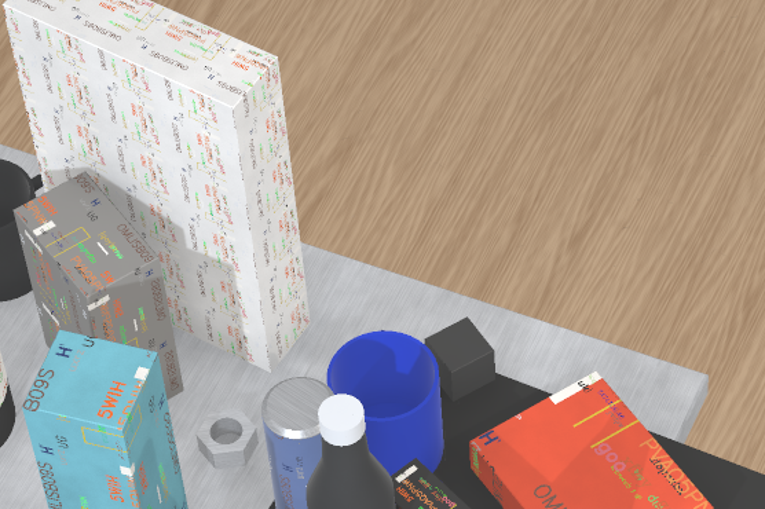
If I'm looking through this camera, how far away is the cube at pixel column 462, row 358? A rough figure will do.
About 220 centimeters.

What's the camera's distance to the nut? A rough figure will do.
About 220 centimeters.

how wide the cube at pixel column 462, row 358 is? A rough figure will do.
About 4 centimeters.

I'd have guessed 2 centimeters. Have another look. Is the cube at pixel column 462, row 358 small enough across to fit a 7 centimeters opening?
Yes.

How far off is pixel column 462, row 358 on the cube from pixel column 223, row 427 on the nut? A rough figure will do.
About 19 centimeters.

